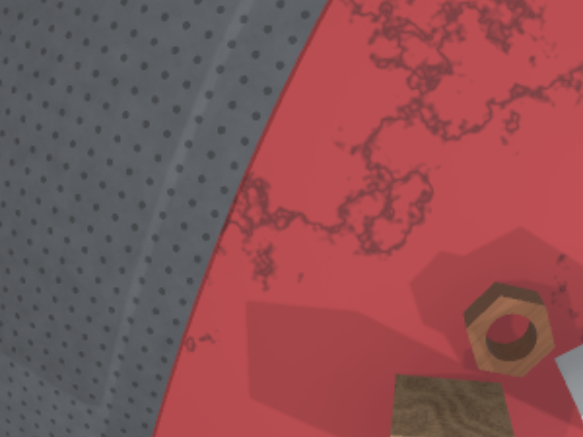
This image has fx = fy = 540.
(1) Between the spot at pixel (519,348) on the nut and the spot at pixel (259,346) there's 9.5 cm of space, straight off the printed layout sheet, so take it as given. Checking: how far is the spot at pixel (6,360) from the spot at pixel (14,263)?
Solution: Approximately 31 cm.
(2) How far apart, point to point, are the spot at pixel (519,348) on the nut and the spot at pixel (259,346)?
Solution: 9.5 cm.
